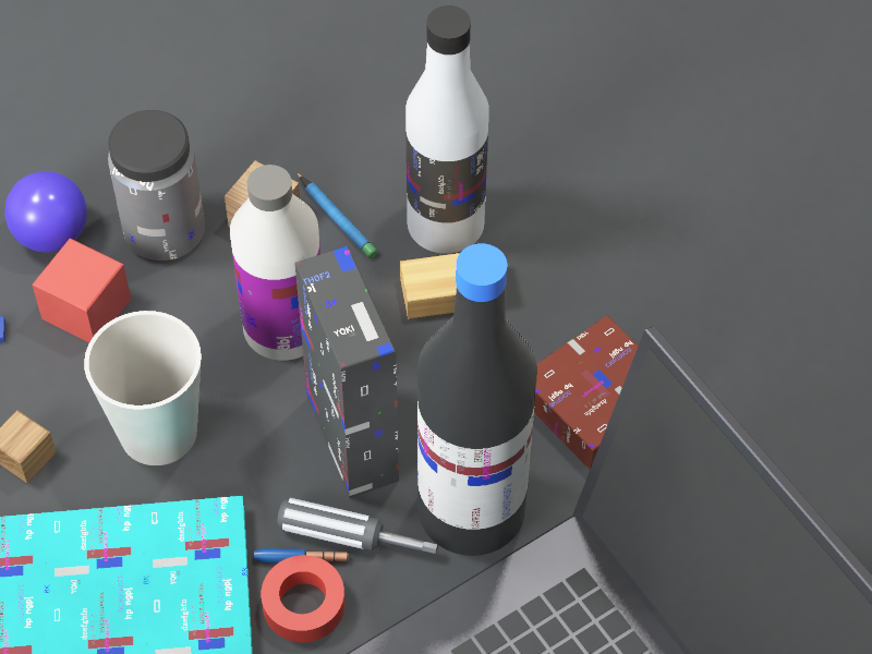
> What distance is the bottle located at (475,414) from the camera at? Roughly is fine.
126 centimetres
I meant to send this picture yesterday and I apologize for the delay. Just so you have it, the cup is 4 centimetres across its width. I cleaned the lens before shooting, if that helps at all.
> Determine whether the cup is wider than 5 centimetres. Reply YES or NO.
NO
